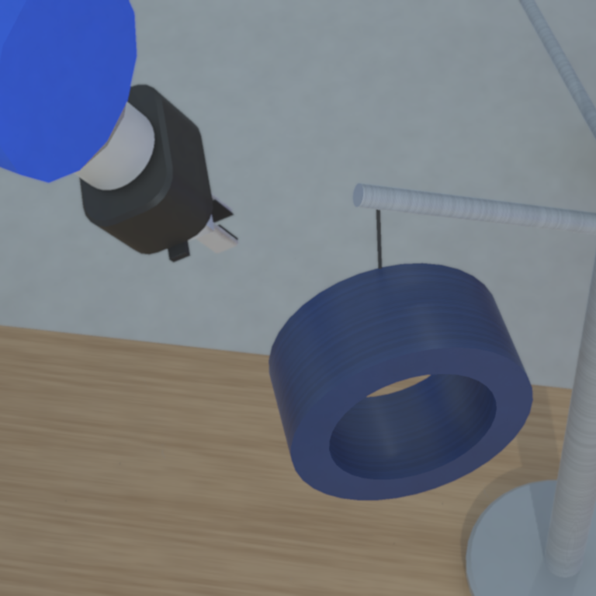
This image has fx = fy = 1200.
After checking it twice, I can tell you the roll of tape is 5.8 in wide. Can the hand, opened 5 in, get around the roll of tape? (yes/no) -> No.
